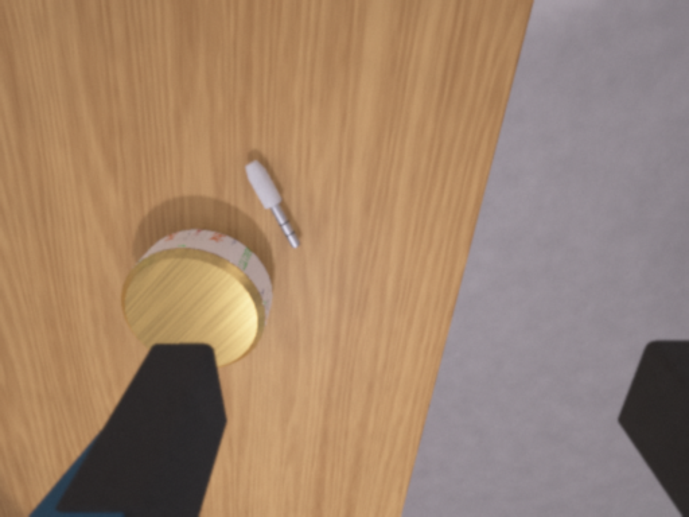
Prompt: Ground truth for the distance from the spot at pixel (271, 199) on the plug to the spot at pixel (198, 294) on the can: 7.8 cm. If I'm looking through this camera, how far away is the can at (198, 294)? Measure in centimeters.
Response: 29.5 cm

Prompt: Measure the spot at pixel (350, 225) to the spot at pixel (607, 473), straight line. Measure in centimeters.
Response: 171.9 cm

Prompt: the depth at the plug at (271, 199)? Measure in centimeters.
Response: 29.4 cm

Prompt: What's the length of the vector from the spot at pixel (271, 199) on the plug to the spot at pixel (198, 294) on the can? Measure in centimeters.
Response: 7.8 cm

